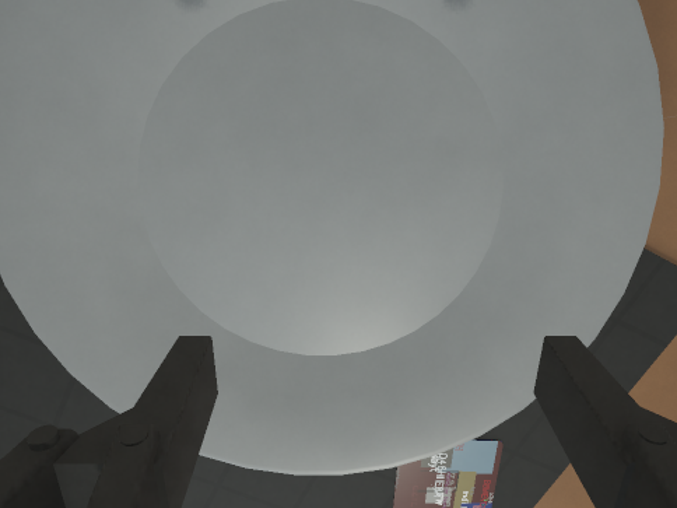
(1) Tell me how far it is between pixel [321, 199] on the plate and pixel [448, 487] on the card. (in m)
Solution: around 0.173 m
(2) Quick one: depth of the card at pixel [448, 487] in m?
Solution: around 0.281 m
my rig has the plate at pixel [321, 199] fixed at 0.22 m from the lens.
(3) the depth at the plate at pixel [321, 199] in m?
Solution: 0.22 m
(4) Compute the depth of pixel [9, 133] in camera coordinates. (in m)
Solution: around 0.195 m
